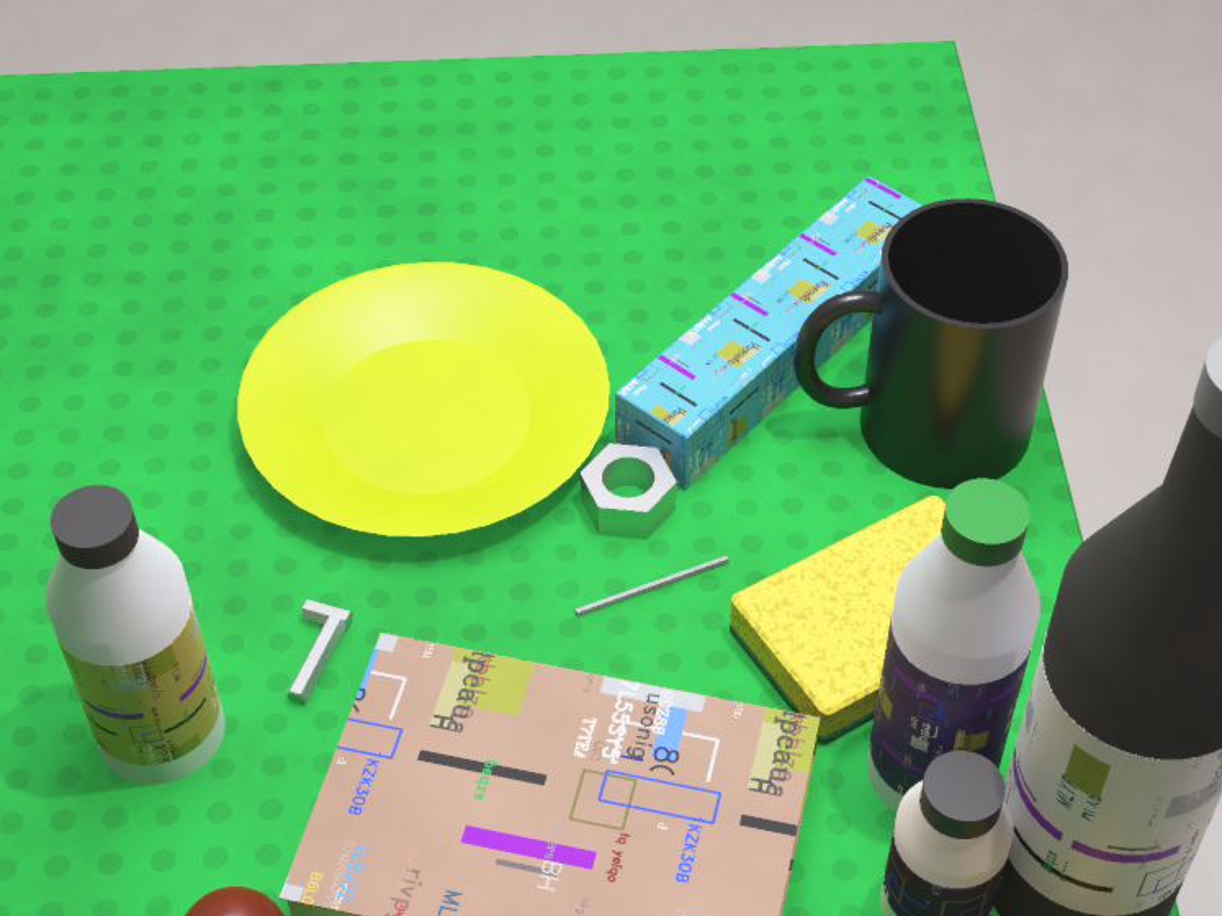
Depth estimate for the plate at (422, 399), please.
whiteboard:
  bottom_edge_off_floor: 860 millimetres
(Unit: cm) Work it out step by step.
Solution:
Real size ≈ 17.5 cm
Endpoints: (238, 419), (608, 378)
Apparent size = √((608 − 238)² + (419 − 378)²) = 372 px
Focal length ≈ 2020 px
Distance from the camera = focal length × real size / apparent size = 2020 × 17.5 / 372 = 95.0 cm
